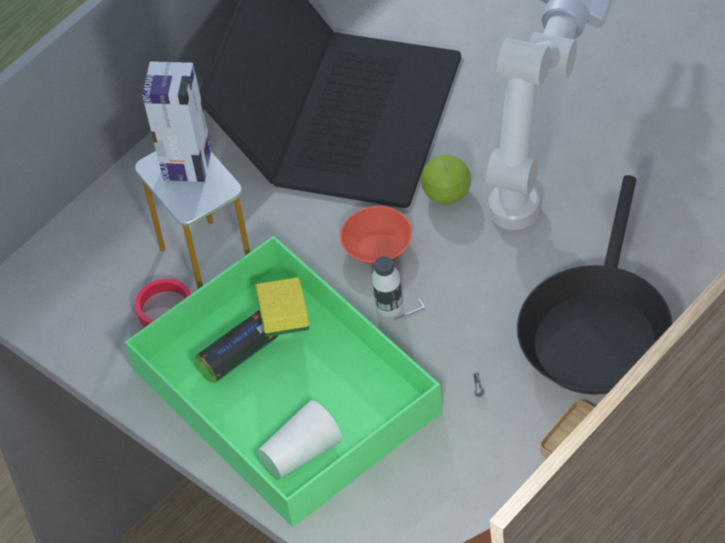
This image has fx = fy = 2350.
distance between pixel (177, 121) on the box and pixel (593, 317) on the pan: 2.4 feet
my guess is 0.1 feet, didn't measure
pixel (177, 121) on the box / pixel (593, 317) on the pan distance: 2.4 feet
